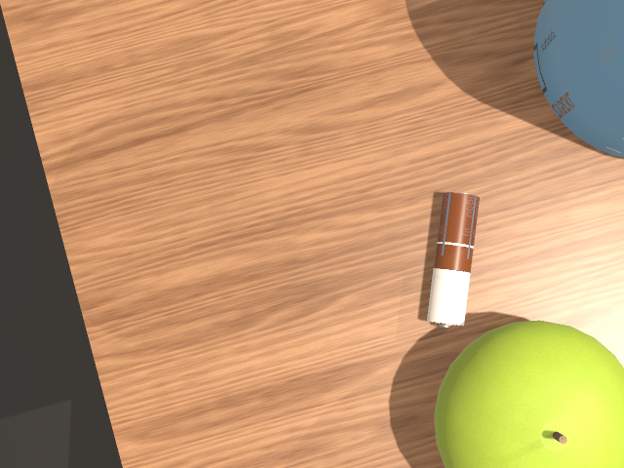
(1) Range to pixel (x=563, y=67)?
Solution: 366 millimetres
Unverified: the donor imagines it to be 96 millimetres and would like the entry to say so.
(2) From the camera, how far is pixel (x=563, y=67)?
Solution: 366 millimetres
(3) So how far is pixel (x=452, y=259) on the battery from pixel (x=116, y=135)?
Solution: 140 millimetres
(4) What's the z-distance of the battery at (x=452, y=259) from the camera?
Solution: 393 millimetres
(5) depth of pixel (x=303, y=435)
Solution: 405 millimetres
